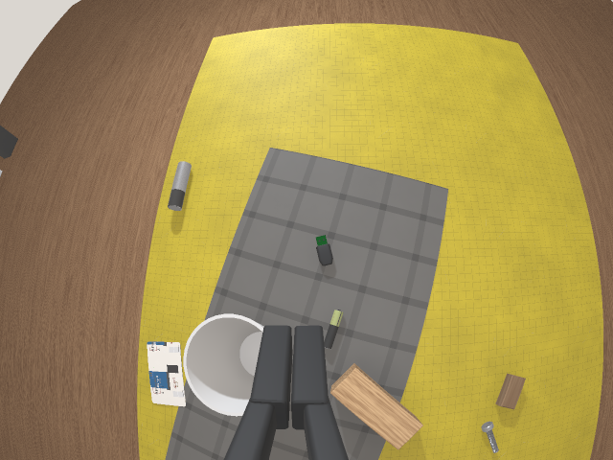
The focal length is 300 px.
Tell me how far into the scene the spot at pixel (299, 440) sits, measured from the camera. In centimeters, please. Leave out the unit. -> 28.5
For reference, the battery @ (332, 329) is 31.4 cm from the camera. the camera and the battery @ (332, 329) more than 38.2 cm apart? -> no
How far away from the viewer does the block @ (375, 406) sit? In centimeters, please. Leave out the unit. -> 25.6
